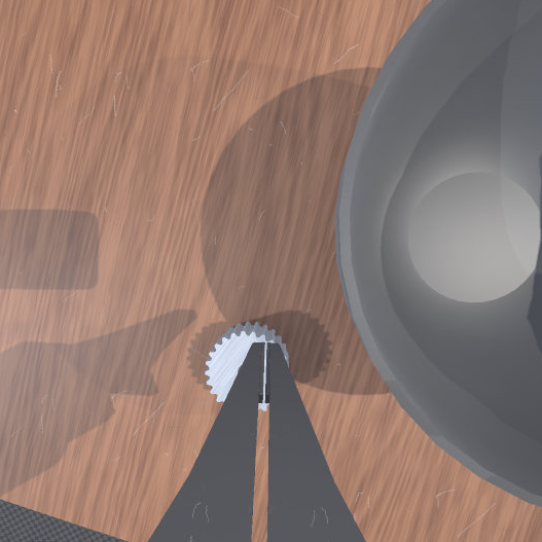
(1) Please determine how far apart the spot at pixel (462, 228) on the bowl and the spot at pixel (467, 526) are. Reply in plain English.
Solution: Estimated: 17.1 cm.
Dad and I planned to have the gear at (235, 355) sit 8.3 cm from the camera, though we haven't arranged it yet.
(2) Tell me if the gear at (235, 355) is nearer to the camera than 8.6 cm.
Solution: no
